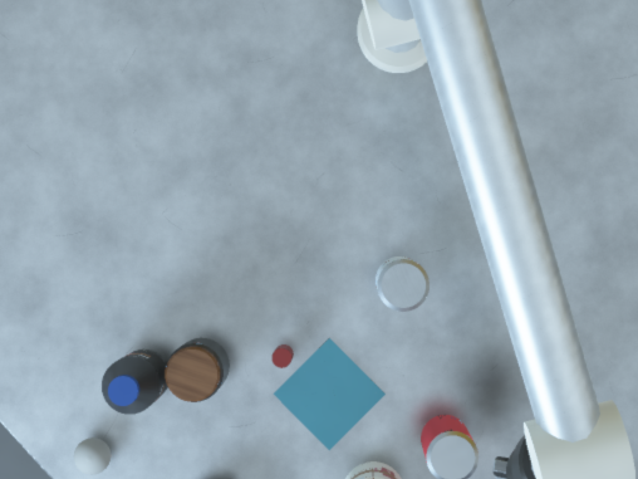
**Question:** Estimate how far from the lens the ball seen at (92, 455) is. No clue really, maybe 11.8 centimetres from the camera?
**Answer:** 157.4 centimetres

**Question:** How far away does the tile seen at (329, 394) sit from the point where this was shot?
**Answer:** 160.4 centimetres

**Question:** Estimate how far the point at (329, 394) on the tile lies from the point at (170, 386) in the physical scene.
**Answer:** 19 centimetres

